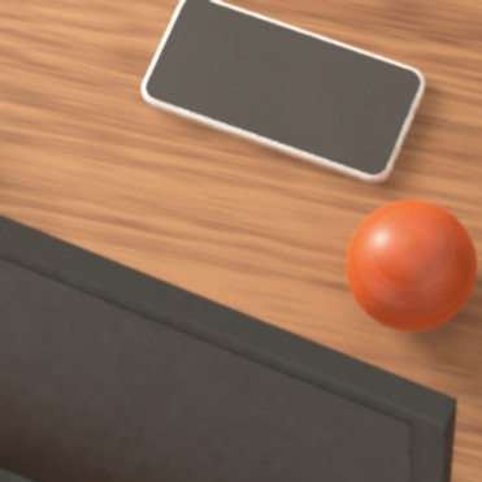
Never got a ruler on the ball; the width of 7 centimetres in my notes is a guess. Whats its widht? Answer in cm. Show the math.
Distance ≈ 95.0 cm
Edge pixels: (365, 312), (458, 219)
Size in the image = √((458 − 365)² + (312 − 219)²) = 132 px
Focal length ≈ 1900 px
Actual size = distance × size in the image / focal length = 95.0 × 132 / 1900 = 6.6 cm
